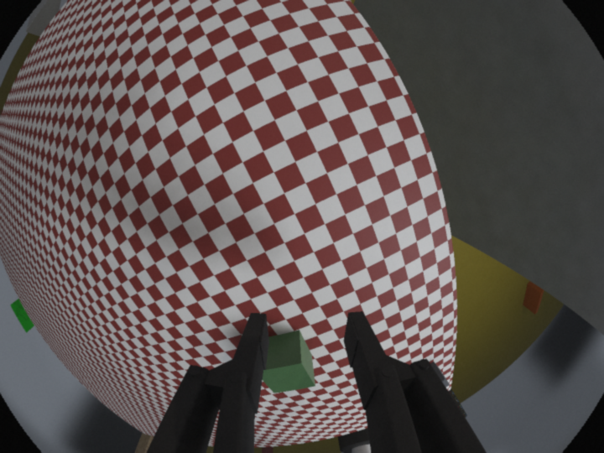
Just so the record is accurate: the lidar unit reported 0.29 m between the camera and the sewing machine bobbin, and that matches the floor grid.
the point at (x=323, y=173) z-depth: 0.13 m.
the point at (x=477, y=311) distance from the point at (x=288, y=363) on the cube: 2.18 m.
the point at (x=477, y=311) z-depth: 1.4 m.
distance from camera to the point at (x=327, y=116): 0.12 m.
